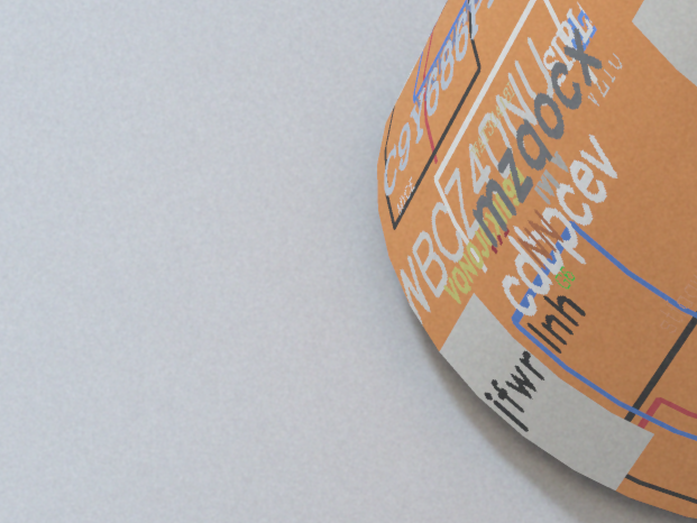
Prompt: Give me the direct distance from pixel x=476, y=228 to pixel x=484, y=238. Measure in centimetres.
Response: ~0.2 cm.

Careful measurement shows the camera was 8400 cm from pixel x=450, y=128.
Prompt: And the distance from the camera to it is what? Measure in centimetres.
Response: I think there's been a mix-up: it looks like 39.7 cm, not 8400 cm.

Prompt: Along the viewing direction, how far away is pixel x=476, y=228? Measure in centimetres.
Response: ~39.4 cm.

